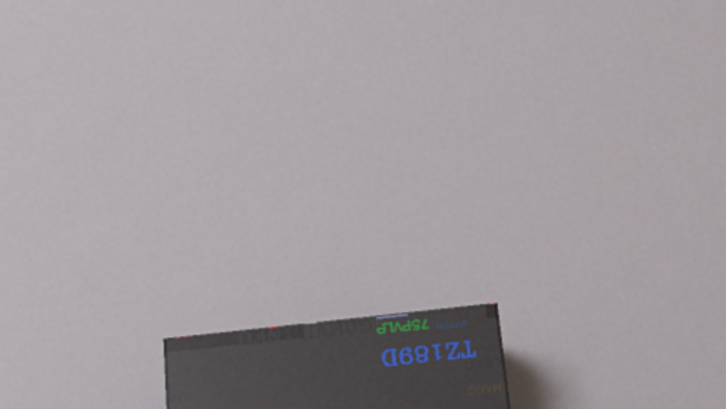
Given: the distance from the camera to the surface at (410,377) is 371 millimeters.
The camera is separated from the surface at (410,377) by 371 millimeters.
